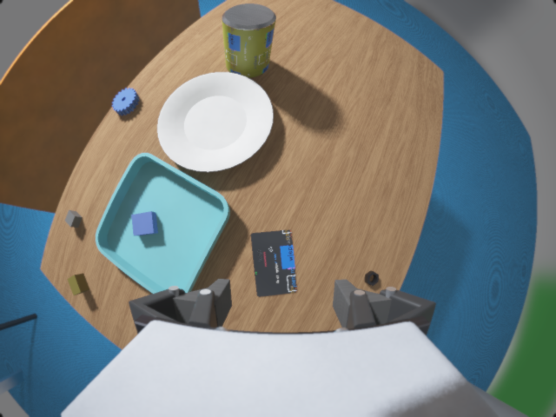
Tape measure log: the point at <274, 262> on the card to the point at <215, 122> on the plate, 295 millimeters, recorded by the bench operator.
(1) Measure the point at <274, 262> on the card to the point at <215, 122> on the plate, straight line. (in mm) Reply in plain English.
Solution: 295 millimeters, as you mentioned.
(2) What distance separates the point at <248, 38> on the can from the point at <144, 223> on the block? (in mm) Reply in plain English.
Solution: It comes to 381 millimeters.
